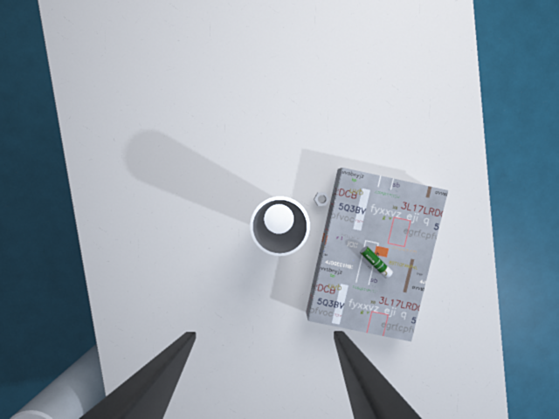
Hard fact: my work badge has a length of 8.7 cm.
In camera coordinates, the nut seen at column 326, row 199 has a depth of 45.7 cm.
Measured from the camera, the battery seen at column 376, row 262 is 42.6 cm away.
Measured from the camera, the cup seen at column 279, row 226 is 46.4 cm away.
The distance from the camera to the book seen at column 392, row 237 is 43.9 cm.
